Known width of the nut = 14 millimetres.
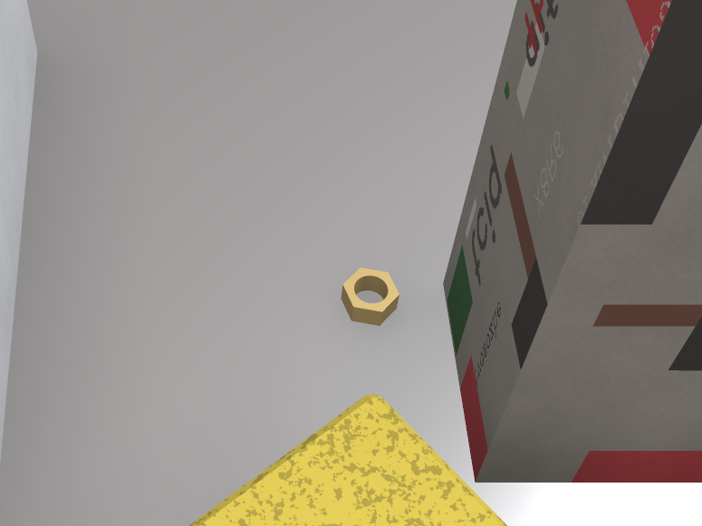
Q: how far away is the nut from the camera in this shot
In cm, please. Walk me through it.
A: Physical size = 1.4 cm (from the question)
Edge pixels: (341, 291), (396, 301)
Apparent size = √((396 − 341)² + (301 − 291)²) = 56 px
Focal length ≈ 1000 px
Depth = focal length × physical size ÷ apparent size = 1000 × 1.4 ÷ 56 = 25.0 cm
